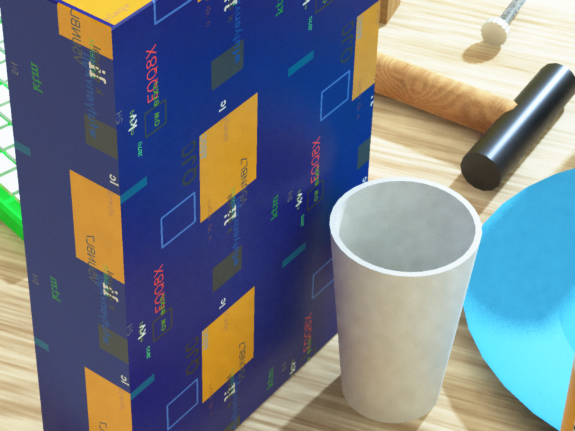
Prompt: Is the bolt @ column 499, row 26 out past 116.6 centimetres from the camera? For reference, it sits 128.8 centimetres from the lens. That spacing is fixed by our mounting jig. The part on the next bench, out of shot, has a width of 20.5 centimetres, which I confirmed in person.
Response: yep

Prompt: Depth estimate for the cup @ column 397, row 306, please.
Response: 92.7 centimetres

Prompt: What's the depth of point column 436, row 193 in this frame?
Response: 96.8 centimetres

